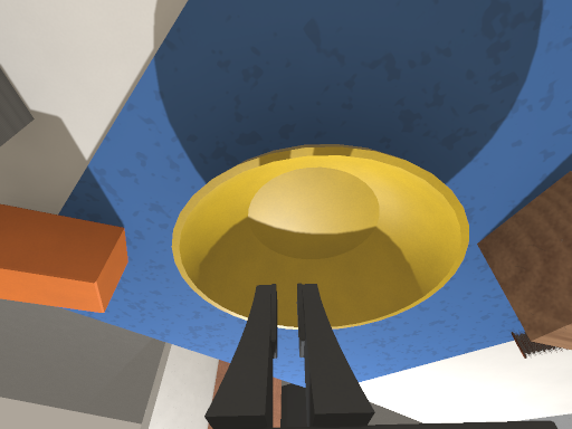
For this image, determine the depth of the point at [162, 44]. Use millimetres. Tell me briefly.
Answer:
Depth: 102 mm.
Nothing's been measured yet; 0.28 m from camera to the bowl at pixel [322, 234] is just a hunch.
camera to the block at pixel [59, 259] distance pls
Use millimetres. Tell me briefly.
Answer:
I'd say 144 mm.
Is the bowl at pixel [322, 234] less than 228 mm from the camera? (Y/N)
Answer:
Y
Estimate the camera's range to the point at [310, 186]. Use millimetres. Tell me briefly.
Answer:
Its depth is about 140 mm.
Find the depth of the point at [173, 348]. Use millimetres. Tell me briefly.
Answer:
Maybe 1679 mm.
